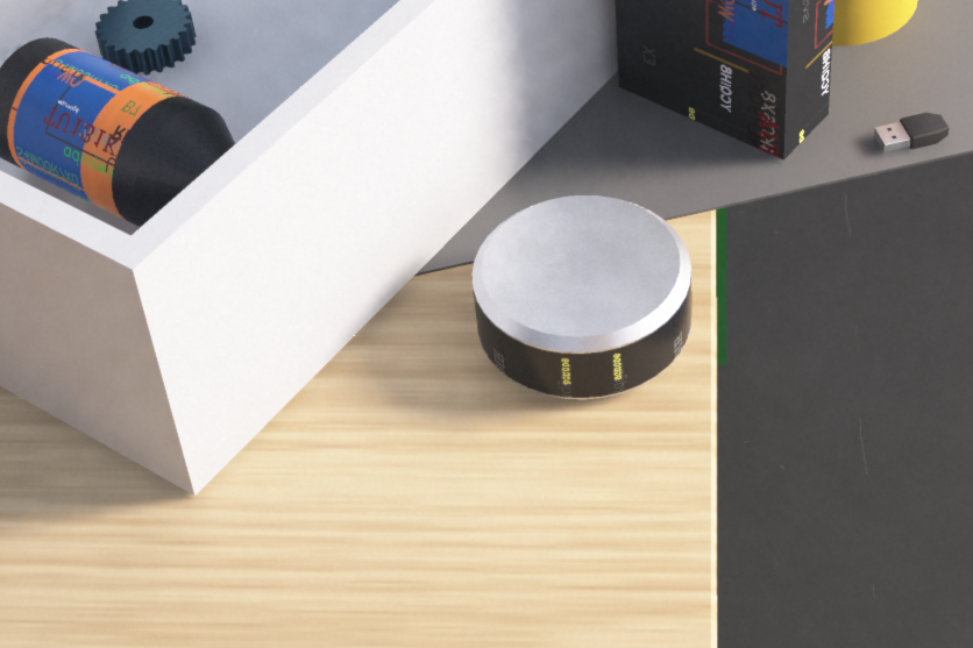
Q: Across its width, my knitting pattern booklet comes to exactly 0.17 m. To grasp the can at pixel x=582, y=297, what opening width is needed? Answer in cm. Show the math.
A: Depth: about 79.6 cm
Edge pixels: (474, 297), (690, 297)
Apparent size = 690 - 474 = 216 px
Focal length: about 2080 px
Real size = depth * apparent size / focal length = 79.6 * 216 / 2080 = 8.3 cm
